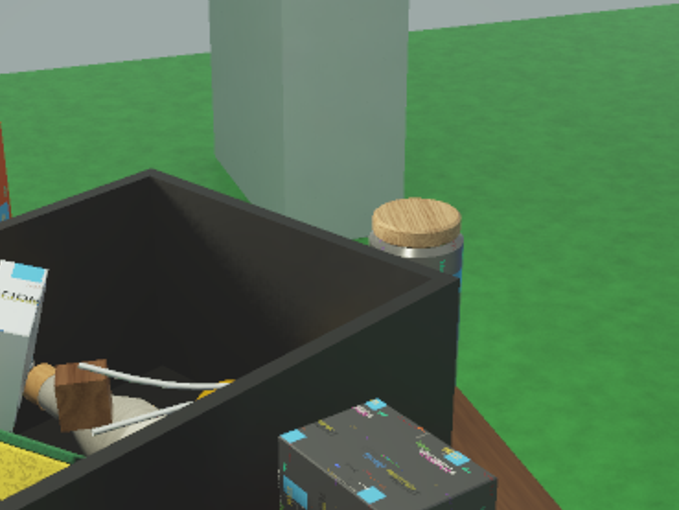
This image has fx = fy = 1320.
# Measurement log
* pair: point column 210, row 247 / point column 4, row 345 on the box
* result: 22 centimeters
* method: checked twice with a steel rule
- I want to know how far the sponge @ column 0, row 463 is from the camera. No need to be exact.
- The depth is 66 centimeters.
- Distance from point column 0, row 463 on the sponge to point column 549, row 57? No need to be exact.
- It comes to 435 centimeters.
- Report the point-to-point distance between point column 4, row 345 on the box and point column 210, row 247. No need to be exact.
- It comes to 22 centimeters.
